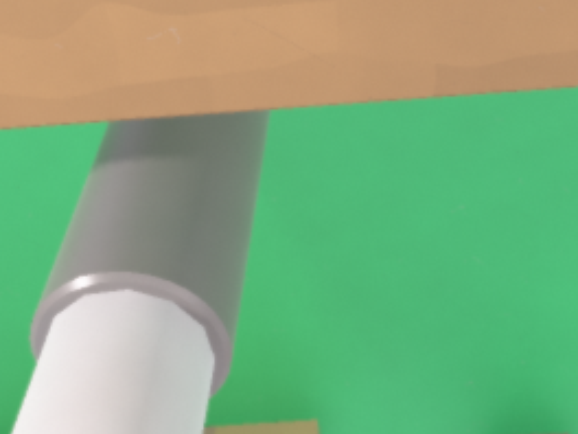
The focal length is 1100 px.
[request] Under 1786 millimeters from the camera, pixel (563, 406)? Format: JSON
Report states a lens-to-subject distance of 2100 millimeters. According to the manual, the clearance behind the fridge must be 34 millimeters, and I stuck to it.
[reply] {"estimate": false}
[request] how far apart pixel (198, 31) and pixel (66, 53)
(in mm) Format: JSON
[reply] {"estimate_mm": 66}
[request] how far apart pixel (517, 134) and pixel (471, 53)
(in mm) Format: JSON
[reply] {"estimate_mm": 1245}
